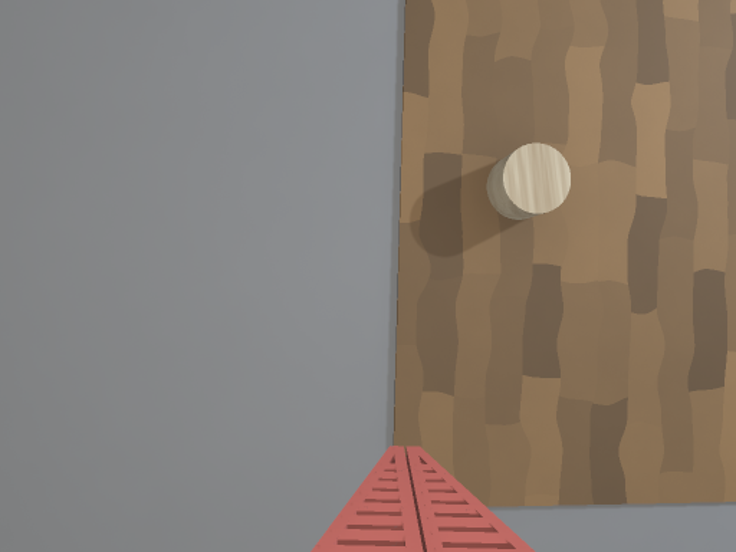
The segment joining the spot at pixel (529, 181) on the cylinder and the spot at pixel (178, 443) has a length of 9 inches.
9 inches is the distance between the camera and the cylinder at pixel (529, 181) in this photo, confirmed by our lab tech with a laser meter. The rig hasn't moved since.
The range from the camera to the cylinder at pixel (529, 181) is 9 inches.
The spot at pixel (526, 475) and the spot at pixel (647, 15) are 10 inches apart.
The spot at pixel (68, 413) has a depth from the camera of 9 inches.
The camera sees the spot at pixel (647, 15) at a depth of 10 inches.
